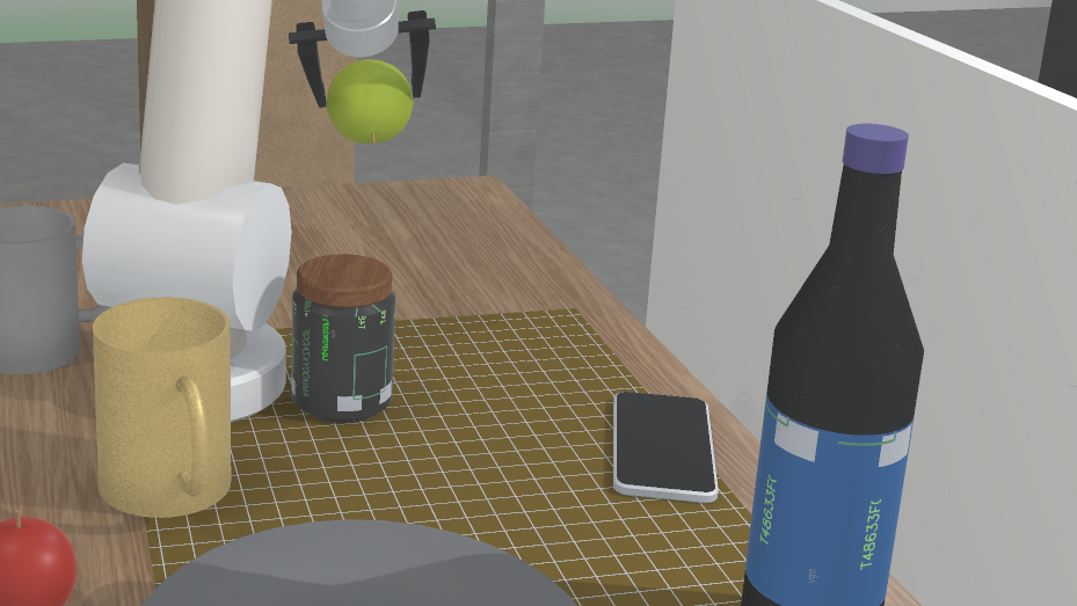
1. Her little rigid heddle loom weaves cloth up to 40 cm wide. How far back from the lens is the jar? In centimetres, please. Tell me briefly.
Along the camera's viewing axis, the jar is 108 cm out.
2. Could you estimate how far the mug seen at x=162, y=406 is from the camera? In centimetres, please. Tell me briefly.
The camera sees the mug seen at x=162, y=406 at a depth of 95.7 cm.
